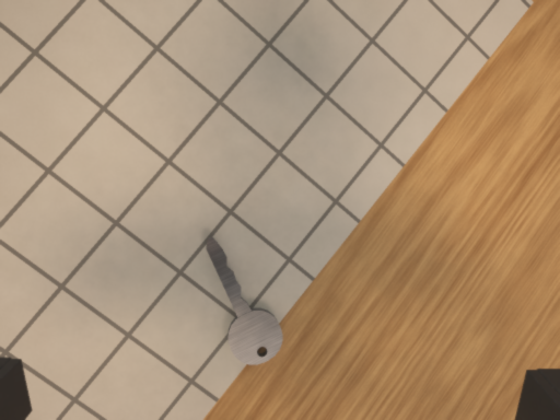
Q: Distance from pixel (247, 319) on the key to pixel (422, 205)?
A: As the crow flies, pixel (247, 319) on the key to pixel (422, 205) is 87 millimetres.
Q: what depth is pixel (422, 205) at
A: Pixel (422, 205) sits 164 millimetres from the camera.
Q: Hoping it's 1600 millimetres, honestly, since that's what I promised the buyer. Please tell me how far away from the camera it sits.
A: Pixel (422, 205) sits 164 millimetres from the camera.
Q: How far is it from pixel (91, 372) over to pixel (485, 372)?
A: Between pixel (91, 372) and pixel (485, 372), the distance is 163 millimetres.
